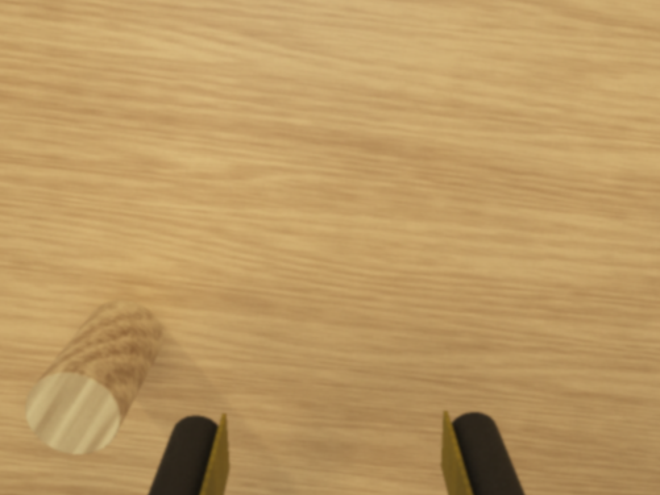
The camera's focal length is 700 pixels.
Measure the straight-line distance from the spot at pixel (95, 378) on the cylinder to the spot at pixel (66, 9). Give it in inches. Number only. 4.7
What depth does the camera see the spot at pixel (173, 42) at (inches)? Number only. 9.1
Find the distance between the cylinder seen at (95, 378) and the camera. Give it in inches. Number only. 8.5
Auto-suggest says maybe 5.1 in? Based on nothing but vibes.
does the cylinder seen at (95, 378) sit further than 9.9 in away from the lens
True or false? false
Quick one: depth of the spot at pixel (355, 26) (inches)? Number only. 9
